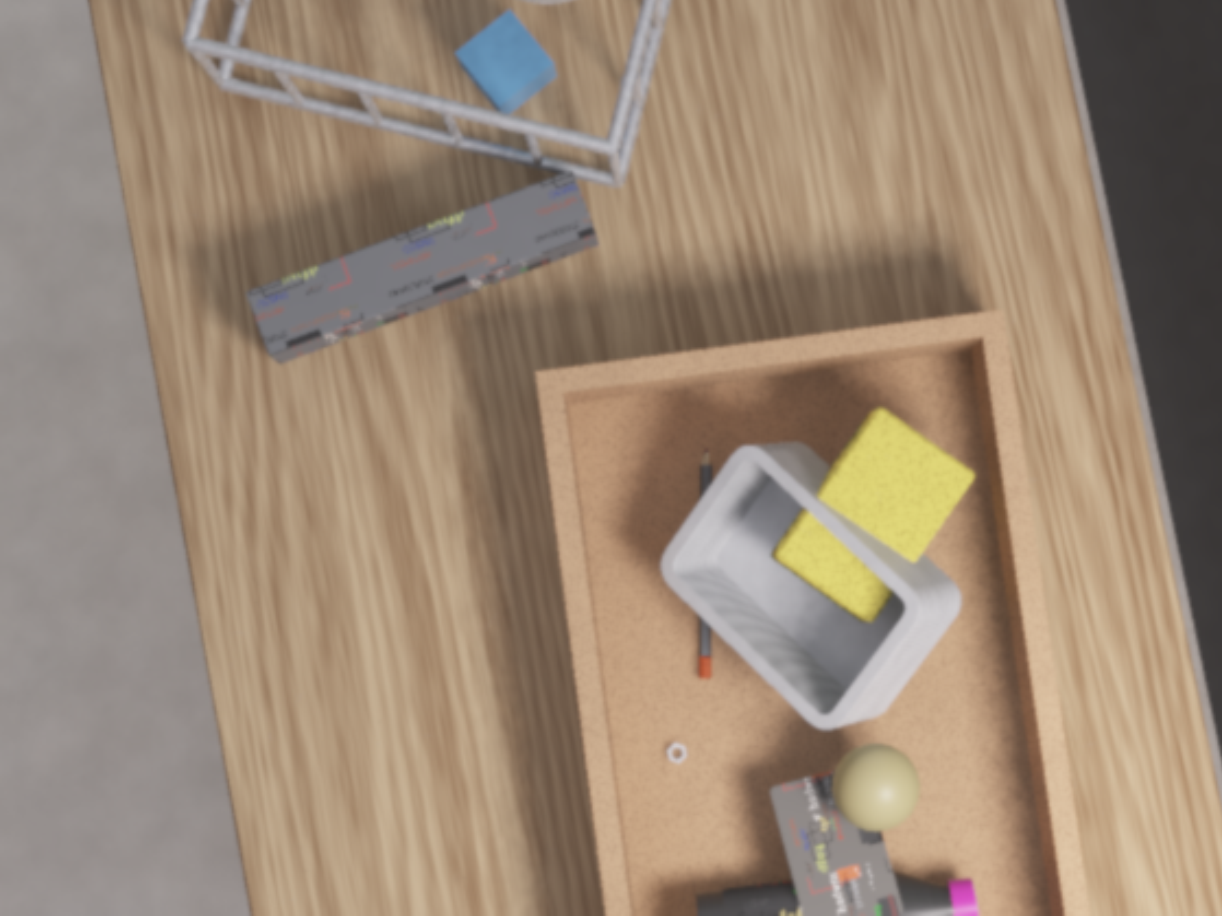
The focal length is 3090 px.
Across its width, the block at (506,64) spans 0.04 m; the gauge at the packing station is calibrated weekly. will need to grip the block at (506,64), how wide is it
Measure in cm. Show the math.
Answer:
True size ~ 4.0 cm (as stated)
Answer: 4.0 cm
